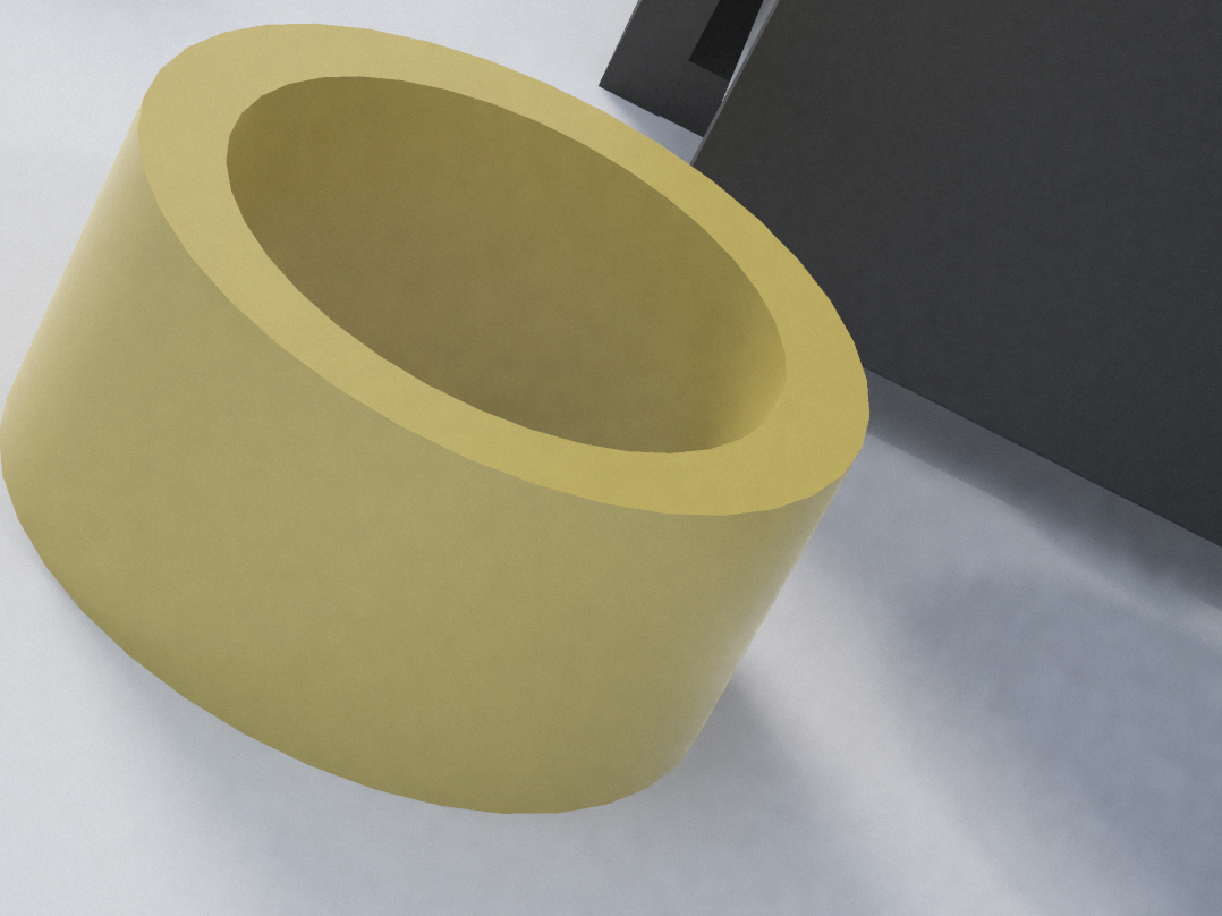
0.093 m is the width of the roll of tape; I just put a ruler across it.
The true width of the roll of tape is 0.093 m.
